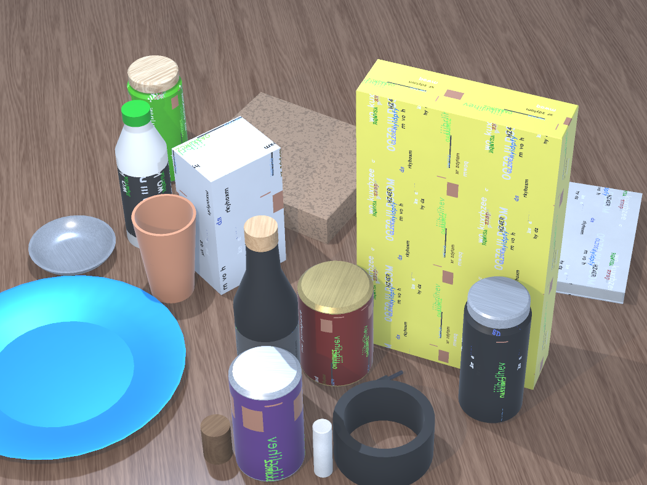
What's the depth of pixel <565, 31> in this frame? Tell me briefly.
The depth of pixel <565, 31> is 6.3 ft.
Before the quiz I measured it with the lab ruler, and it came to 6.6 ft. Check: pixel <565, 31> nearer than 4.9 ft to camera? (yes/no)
no
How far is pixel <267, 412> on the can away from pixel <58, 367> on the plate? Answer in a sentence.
The Euclidean distance from pixel <267, 412> on the can to pixel <58, 367> on the plate measures 1 ft.
